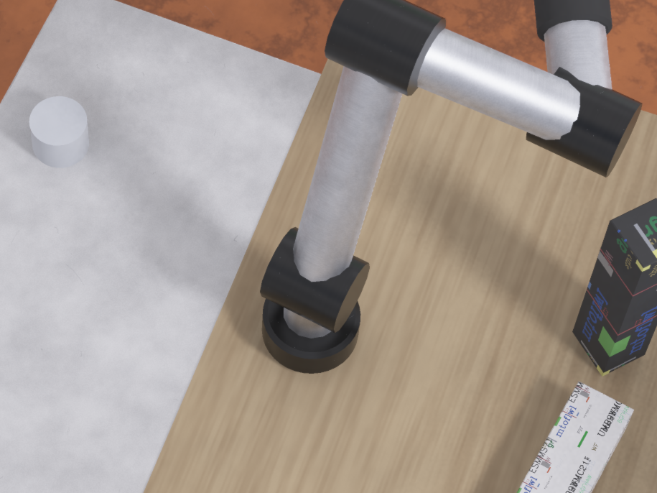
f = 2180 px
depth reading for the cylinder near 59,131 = 1.8 m
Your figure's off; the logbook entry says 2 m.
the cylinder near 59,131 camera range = 2 m
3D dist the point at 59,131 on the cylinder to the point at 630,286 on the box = 0.5 m
